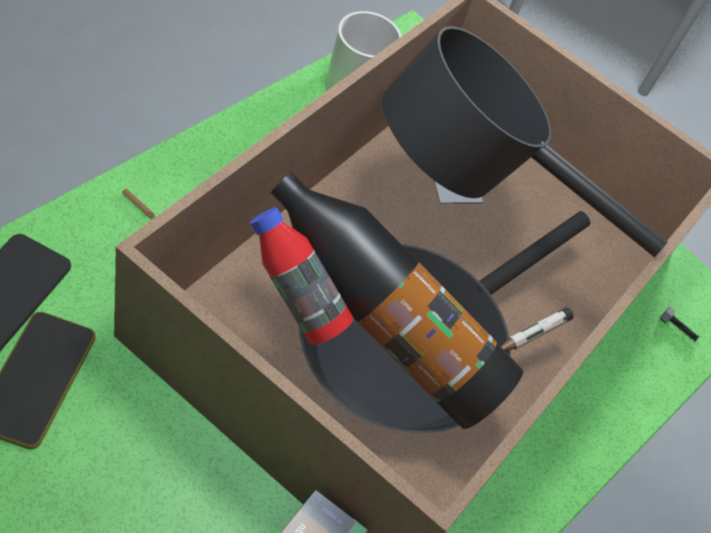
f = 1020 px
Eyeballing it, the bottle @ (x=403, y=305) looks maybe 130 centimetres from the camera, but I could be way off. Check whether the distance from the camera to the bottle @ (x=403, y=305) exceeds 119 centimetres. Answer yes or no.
no
